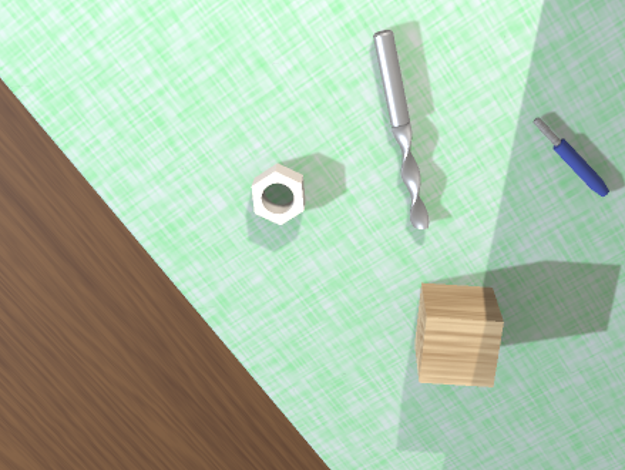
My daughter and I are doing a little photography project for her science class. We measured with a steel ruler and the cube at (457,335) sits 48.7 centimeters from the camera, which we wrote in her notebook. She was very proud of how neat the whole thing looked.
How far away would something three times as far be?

146.1 centimeters

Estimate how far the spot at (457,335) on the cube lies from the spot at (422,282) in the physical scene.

approximately 5 centimeters

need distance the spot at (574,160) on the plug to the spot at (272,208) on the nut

approximately 17.7 centimeters

